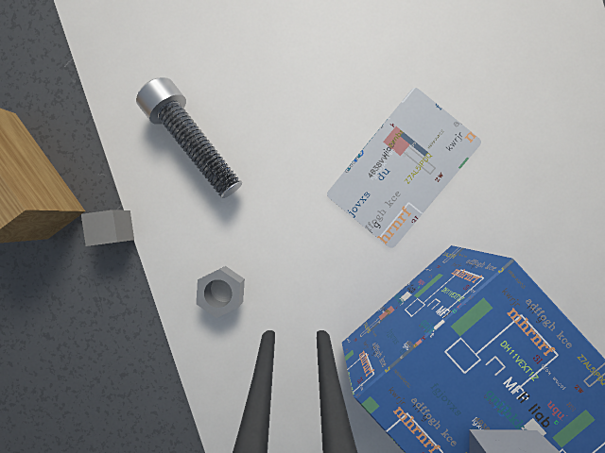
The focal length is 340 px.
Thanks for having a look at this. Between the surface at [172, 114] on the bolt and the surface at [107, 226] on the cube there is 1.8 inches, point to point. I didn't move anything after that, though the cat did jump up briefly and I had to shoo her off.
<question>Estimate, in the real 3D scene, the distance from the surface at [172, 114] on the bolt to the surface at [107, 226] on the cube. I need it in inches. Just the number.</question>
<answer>1.8</answer>
